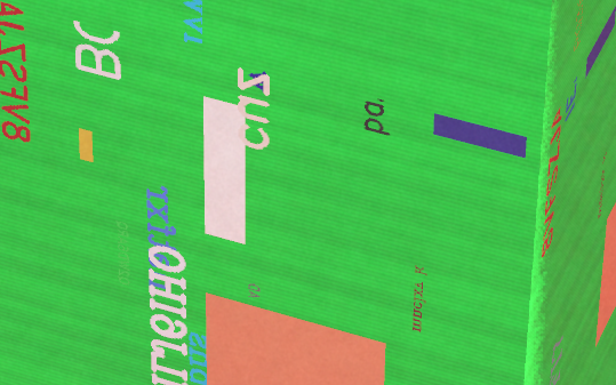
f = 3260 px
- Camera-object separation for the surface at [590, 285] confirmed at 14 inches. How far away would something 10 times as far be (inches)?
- 140 inches
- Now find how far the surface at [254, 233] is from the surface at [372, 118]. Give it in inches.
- 0.9 inches
